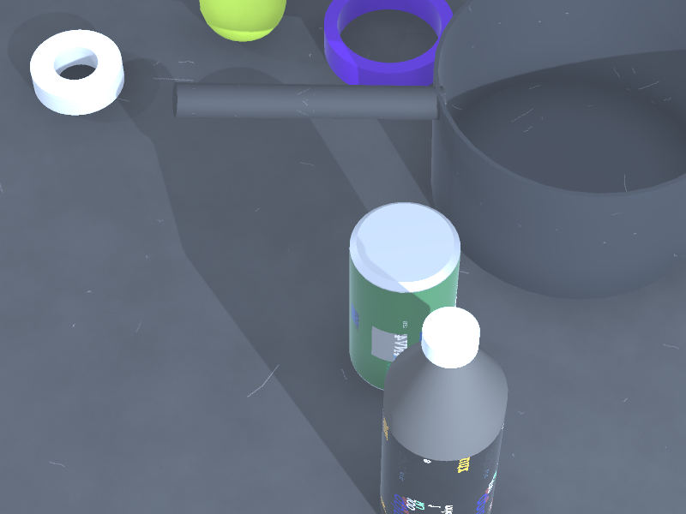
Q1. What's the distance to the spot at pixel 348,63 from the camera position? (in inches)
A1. 48.2 inches

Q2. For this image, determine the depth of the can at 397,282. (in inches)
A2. 39 inches

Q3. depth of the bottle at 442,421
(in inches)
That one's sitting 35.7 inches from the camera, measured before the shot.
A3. 35.7 inches

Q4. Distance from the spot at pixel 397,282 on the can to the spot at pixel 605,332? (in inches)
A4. 7.5 inches

